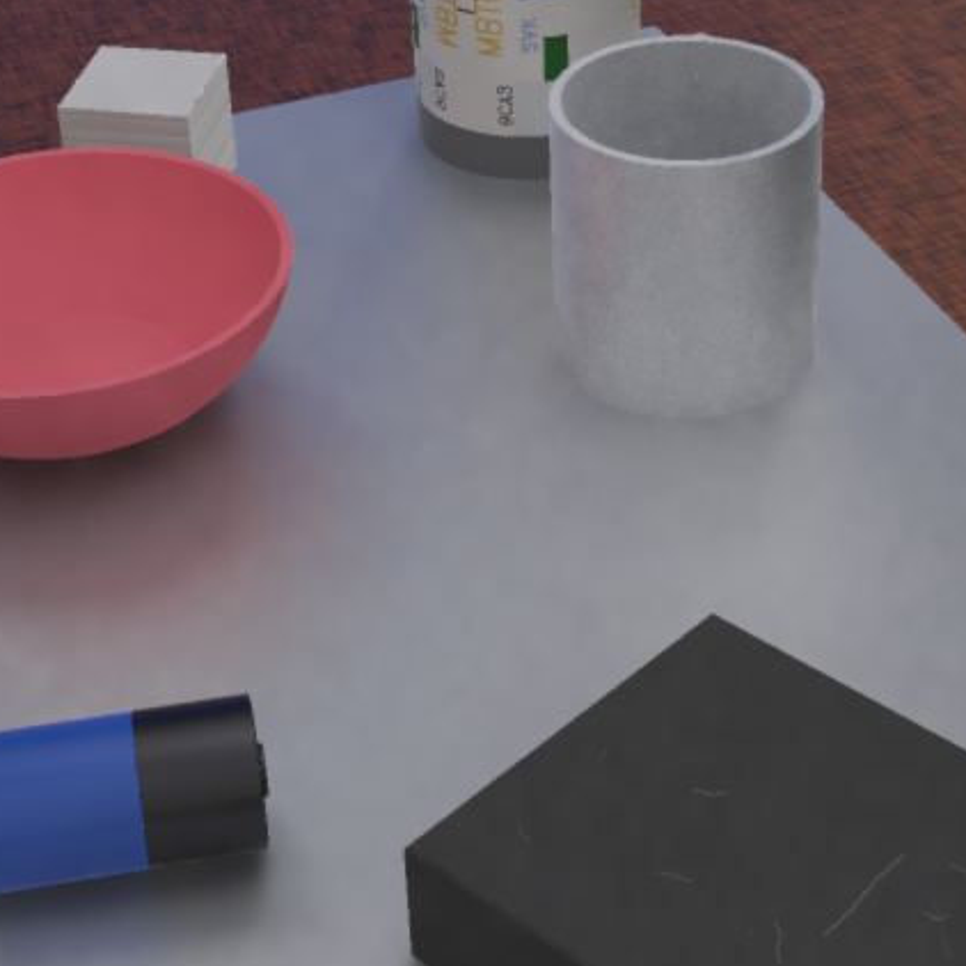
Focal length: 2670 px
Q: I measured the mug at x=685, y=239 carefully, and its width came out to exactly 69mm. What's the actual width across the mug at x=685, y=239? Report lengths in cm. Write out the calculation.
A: Physical size ≈ 6.9 cm (your figure)
Answer: 6.9 cm
